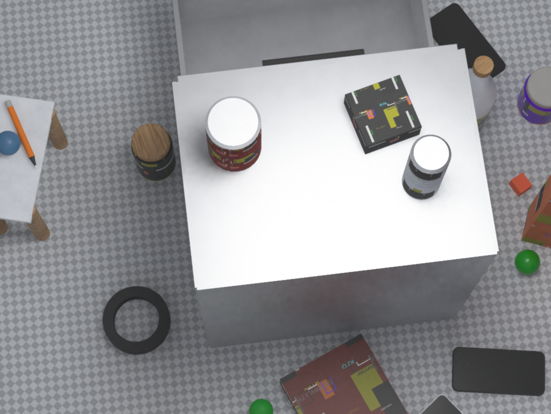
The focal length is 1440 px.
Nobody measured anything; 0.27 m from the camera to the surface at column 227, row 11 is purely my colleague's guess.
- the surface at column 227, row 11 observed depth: 2.35 m.
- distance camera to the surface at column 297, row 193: 1.97 m.
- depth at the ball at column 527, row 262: 2.39 m.
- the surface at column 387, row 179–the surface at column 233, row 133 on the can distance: 0.24 m.
